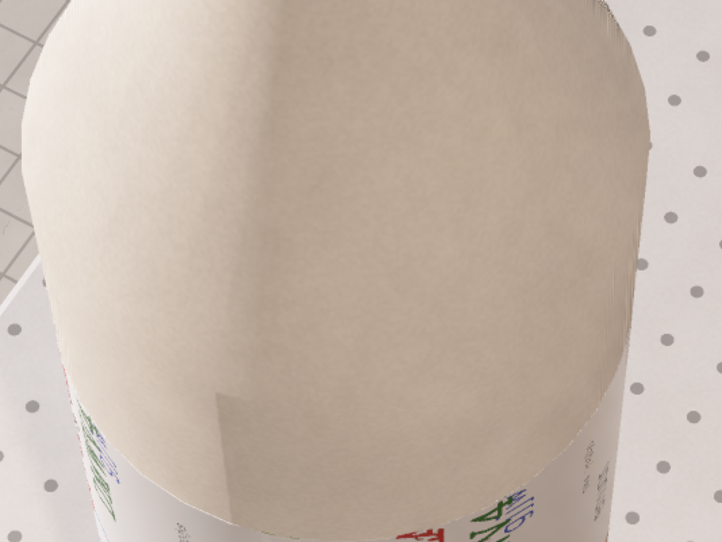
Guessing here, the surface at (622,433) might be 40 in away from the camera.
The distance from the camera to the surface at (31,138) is 15 in.
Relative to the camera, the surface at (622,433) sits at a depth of 23 in.
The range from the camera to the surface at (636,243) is 16 in.
